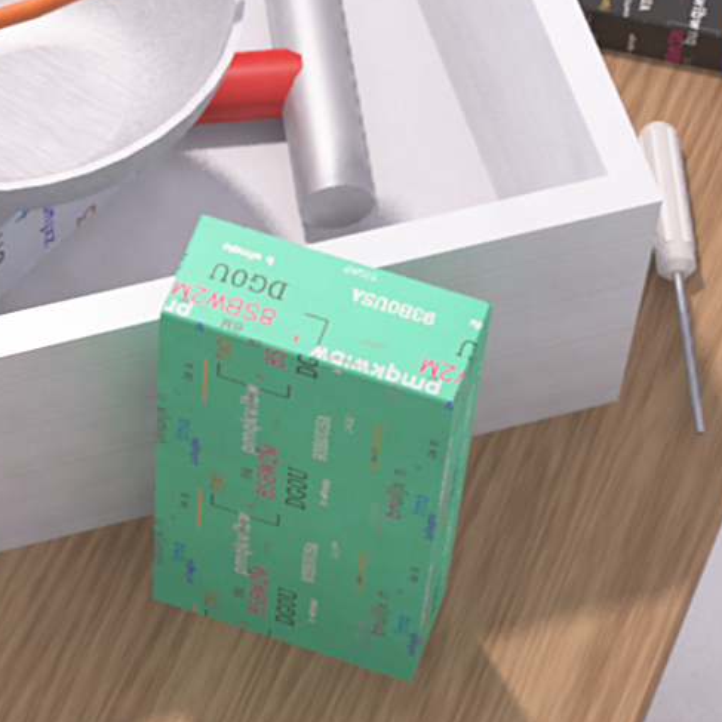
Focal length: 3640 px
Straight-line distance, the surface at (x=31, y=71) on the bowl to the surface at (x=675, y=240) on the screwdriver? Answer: around 0.232 m
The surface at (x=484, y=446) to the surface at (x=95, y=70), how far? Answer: around 0.182 m
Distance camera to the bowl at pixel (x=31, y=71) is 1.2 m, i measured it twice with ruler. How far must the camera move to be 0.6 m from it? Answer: 0.6 m
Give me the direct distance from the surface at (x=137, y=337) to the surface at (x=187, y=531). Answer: around 0.07 m
